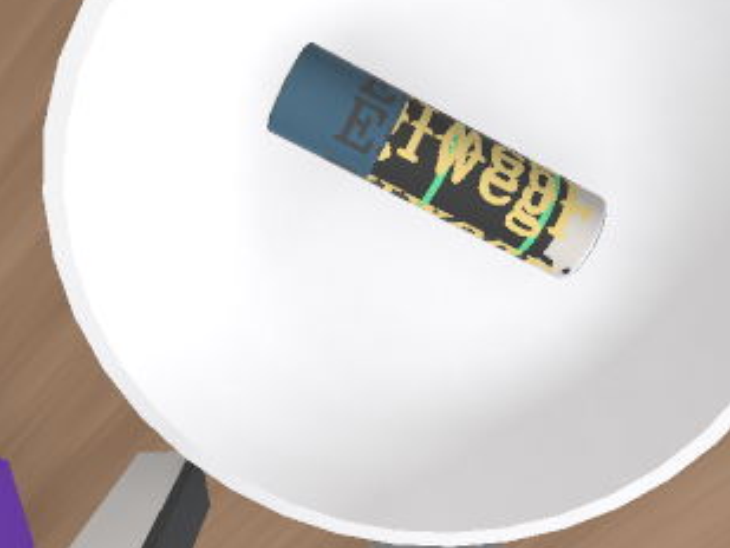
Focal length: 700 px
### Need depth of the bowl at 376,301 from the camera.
About 123 millimetres.

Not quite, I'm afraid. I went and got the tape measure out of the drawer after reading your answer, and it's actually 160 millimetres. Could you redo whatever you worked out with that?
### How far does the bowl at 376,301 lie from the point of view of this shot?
160 millimetres.

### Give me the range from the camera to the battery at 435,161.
About 126 millimetres.

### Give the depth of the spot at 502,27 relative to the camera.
About 132 millimetres.

